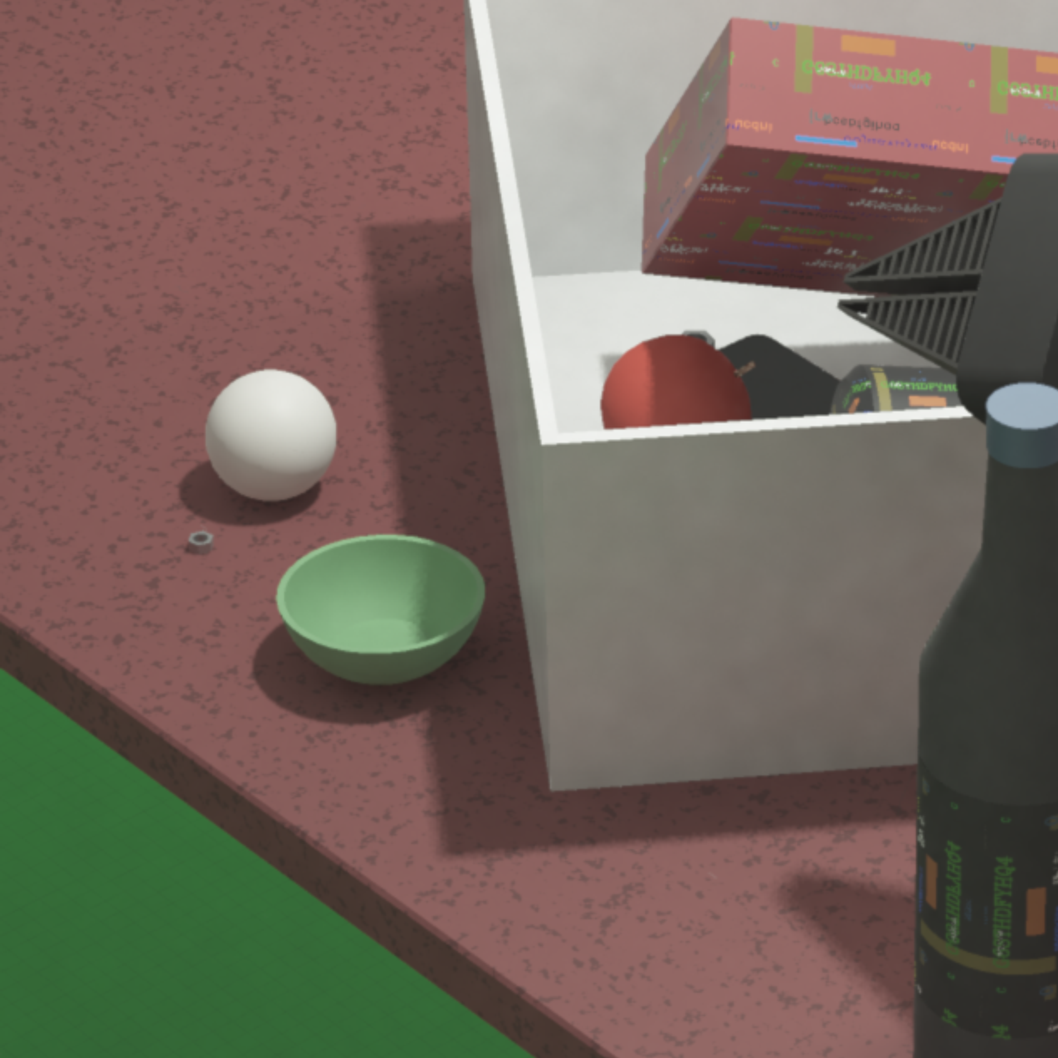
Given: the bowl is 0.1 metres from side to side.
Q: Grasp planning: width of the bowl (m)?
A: 0.1 metres.
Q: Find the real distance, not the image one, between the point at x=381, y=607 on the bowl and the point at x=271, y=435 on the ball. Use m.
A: 0.12 metres.
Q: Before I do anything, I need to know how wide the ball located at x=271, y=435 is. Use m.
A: 0.07 metres.
